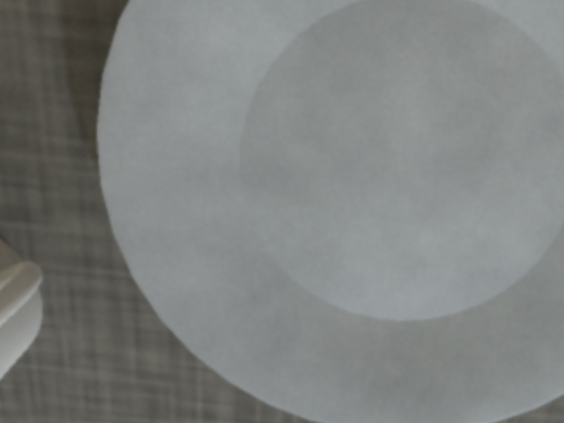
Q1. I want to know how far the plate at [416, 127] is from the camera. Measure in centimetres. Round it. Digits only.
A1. 27

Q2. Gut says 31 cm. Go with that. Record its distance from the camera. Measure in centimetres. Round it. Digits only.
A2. 27

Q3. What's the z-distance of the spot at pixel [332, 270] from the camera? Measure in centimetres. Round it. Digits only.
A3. 30

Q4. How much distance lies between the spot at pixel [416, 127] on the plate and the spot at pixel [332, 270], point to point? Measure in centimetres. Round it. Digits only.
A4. 8

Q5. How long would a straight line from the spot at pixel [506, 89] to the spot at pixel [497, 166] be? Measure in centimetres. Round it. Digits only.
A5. 3

